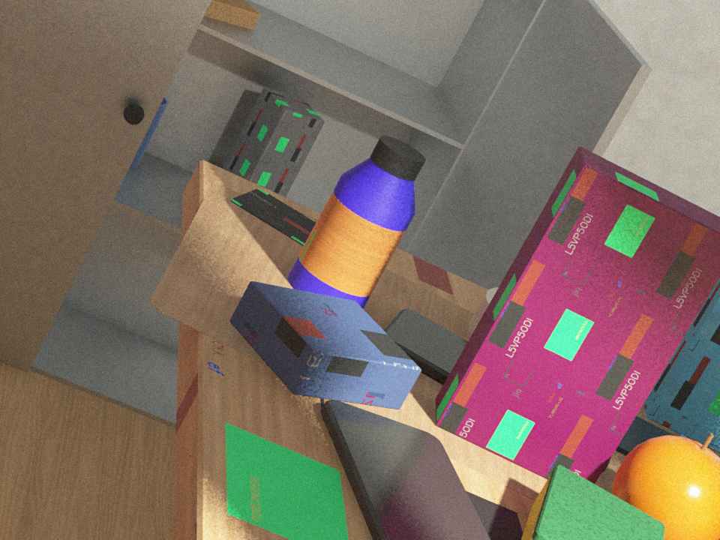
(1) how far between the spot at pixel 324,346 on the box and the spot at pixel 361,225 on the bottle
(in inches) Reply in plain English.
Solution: It comes to 5.3 inches.
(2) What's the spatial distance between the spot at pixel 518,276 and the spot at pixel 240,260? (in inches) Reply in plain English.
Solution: Approximately 7.5 inches.
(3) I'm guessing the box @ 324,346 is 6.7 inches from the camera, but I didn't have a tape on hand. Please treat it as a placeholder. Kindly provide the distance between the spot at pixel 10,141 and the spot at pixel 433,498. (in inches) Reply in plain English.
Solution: About 71.5 inches.
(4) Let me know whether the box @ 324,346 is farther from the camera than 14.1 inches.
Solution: yes
